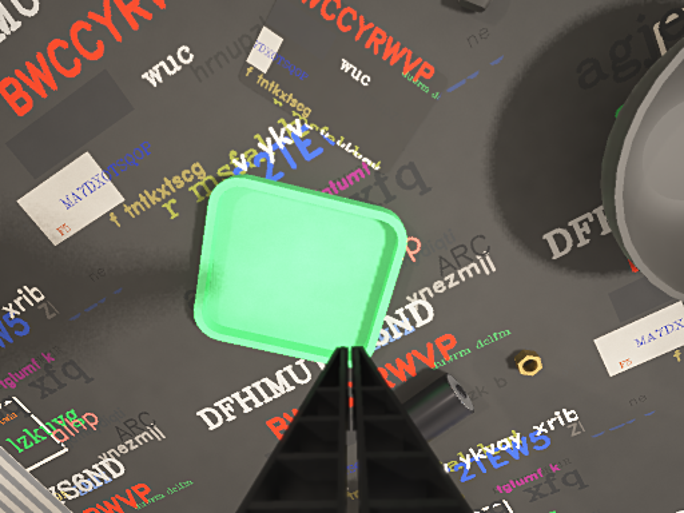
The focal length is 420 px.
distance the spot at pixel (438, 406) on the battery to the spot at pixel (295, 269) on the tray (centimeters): 11.1
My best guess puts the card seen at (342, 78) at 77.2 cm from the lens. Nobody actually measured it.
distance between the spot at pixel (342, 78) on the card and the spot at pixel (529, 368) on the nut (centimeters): 19.4
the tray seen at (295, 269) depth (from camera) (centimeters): 23.3
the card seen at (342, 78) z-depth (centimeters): 20.2
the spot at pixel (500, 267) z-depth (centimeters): 23.4
